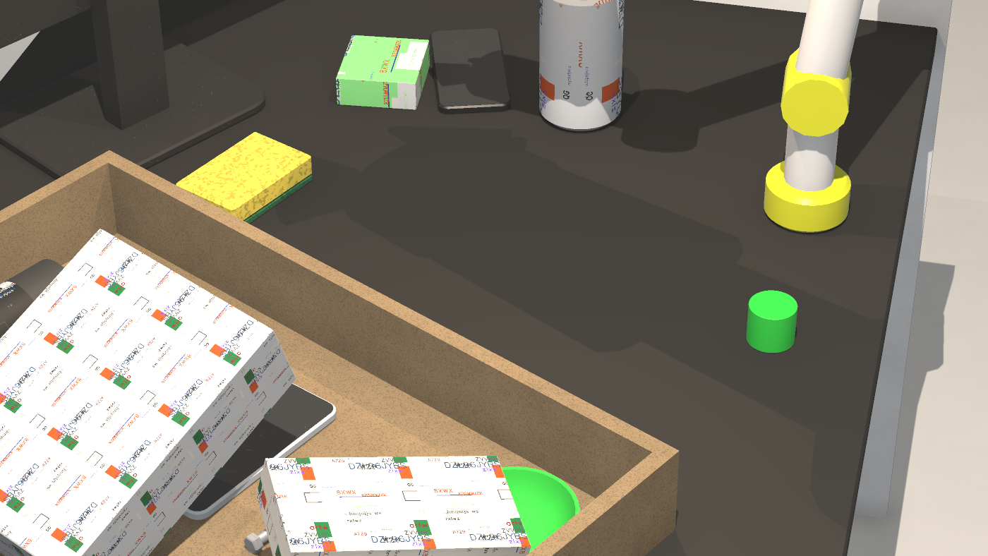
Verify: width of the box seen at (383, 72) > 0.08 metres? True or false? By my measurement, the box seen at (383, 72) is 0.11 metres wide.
true

